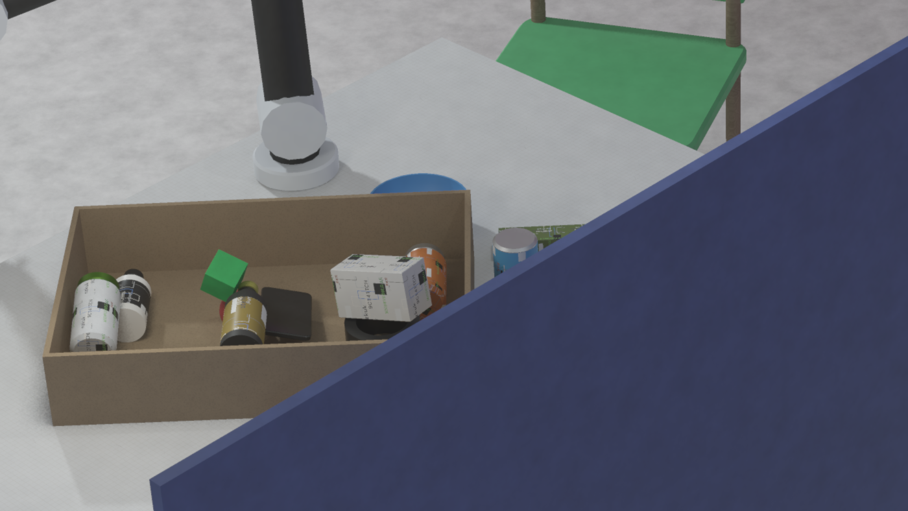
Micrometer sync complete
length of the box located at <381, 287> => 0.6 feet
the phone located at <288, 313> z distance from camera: 18.6 feet
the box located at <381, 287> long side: 0.6 feet
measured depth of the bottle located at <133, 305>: 18.7 feet
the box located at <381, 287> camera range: 18.2 feet
